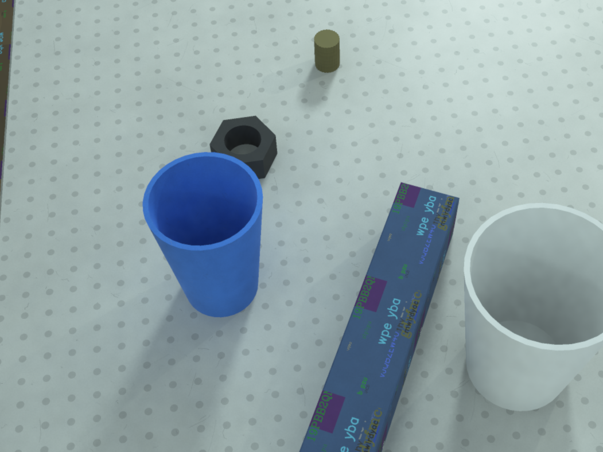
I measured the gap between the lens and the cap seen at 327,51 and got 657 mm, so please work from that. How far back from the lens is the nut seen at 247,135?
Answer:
approx. 634 mm
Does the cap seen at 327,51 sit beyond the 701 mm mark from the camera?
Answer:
nope
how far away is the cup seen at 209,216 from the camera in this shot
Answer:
approx. 559 mm
